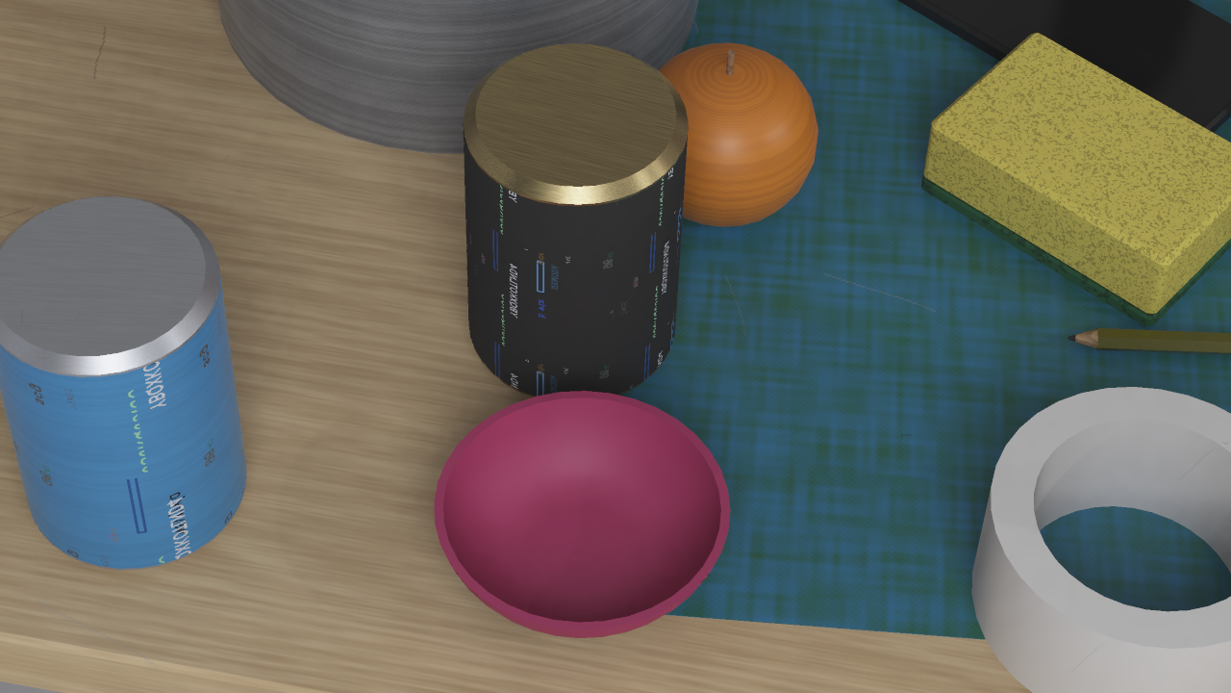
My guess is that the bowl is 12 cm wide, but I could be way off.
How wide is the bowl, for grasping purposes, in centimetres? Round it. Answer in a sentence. For the bowl, the width is 10 cm.
